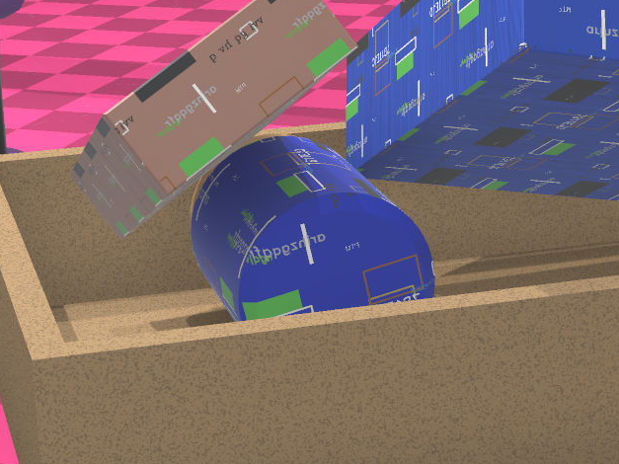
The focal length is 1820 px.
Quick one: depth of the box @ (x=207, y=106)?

639 mm.

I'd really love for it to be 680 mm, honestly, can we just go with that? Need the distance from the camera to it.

639 mm.

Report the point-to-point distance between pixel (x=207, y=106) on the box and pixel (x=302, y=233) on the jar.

96 mm.

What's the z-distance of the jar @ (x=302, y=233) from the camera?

718 mm.

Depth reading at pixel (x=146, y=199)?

675 mm.

